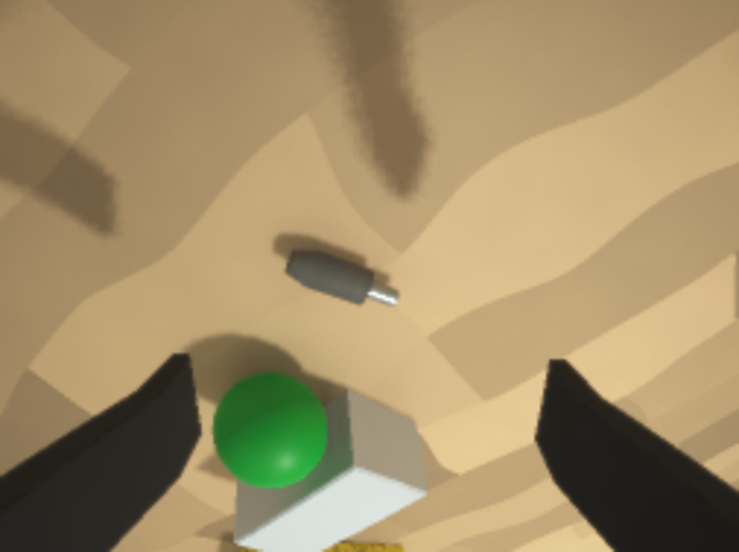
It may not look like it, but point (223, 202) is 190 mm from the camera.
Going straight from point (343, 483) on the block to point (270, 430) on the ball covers 50 mm.
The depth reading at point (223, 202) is 190 mm.
